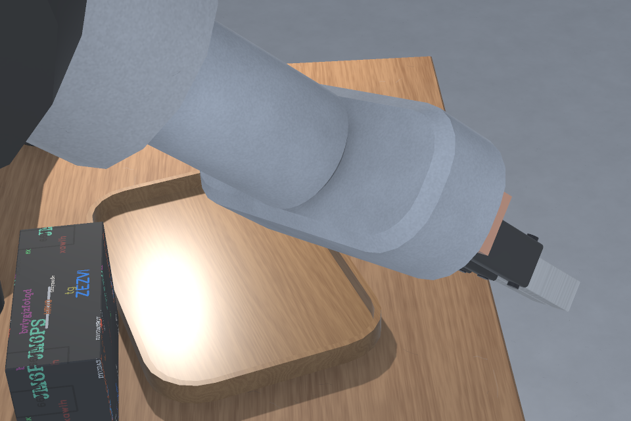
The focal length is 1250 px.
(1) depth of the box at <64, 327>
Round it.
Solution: 0.87 meters
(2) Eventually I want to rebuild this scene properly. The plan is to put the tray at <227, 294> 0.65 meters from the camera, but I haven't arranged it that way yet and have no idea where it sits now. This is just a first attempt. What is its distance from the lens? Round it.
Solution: 1.04 meters
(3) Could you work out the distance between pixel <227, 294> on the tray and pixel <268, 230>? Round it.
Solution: 0.09 meters
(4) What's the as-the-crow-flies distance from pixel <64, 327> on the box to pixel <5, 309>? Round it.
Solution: 0.19 meters
